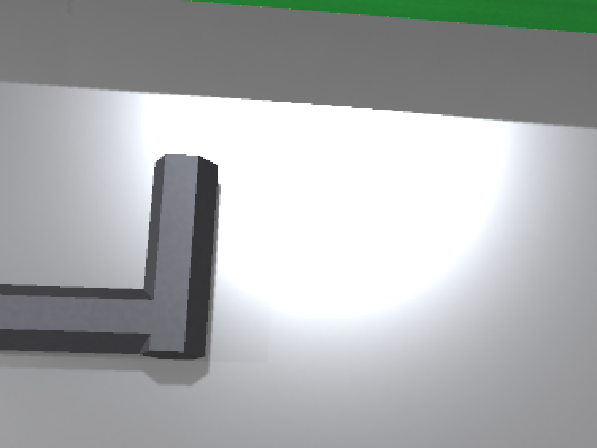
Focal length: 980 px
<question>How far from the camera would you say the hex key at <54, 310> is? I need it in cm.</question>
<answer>about 11.2 centimetres</answer>
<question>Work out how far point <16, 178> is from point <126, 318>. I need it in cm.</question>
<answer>about 2.5 centimetres</answer>
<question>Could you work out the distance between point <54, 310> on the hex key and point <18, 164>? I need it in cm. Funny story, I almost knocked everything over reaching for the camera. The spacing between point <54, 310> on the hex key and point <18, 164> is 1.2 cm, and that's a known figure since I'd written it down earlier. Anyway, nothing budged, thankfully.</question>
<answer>1.2 centimetres</answer>
